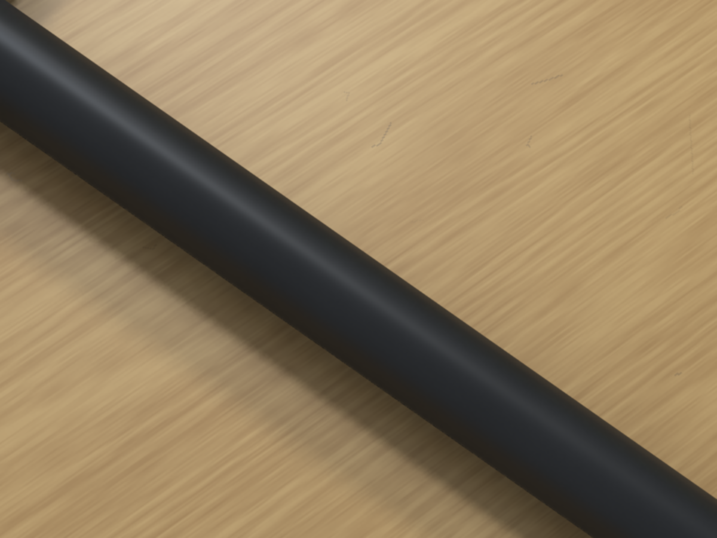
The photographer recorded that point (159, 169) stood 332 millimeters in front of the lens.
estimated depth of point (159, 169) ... 332 millimeters.
